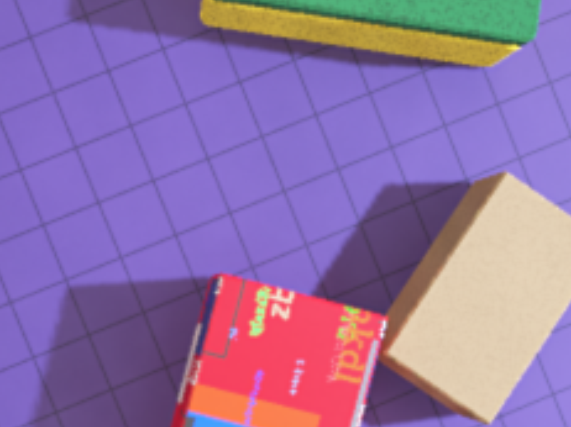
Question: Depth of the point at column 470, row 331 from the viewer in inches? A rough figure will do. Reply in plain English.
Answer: Along the camera's viewing axis, the point at column 470, row 331 is 10in out.

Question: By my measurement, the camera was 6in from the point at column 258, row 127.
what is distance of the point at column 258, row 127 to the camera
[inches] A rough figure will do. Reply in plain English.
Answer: The camera depth at the point at column 258, row 127 is 6in.

